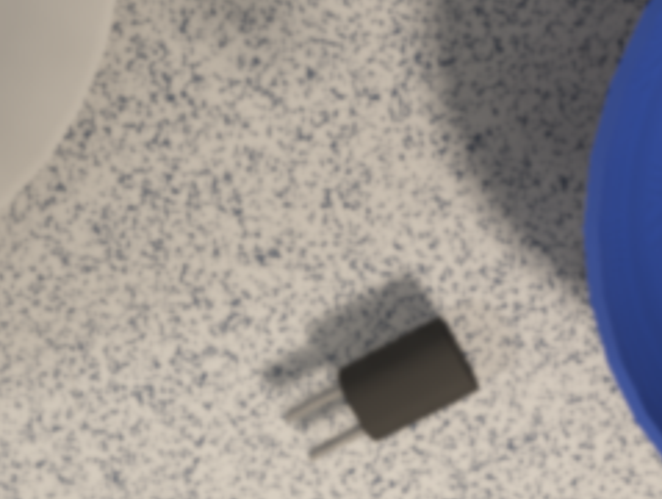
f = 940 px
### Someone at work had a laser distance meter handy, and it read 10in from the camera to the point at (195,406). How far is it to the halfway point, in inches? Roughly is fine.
5in

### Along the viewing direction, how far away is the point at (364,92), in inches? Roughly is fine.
about 9in

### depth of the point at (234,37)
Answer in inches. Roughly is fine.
about 9in

